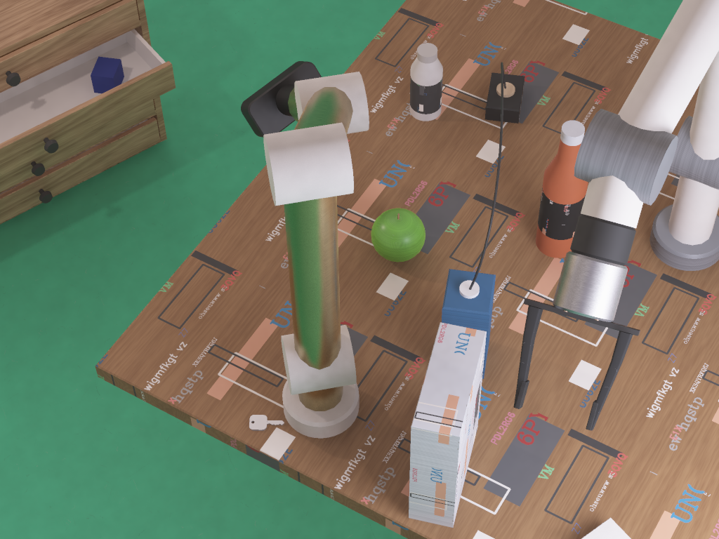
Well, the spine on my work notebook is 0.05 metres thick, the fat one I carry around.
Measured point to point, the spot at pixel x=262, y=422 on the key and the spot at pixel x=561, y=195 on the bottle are 0.5 metres apart.
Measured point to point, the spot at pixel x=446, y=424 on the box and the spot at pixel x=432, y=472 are 0.09 metres apart.
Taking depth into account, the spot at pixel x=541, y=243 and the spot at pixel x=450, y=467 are 0.48 metres apart.
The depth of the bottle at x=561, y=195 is 1.96 metres.
